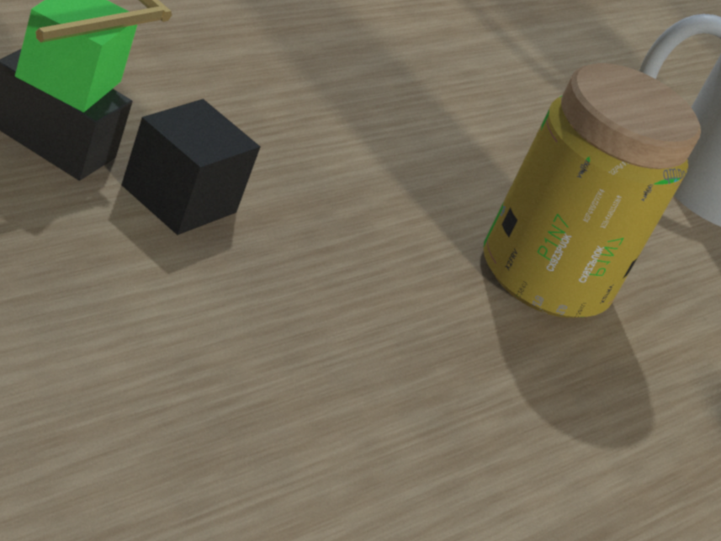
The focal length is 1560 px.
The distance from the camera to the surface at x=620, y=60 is 96 centimeters.
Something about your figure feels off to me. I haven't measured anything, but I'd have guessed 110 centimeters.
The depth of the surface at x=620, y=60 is 96 centimeters.
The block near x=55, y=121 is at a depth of 68 centimeters.
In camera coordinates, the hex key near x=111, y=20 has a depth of 66 centimeters.
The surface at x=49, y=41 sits 66 centimeters from the camera.
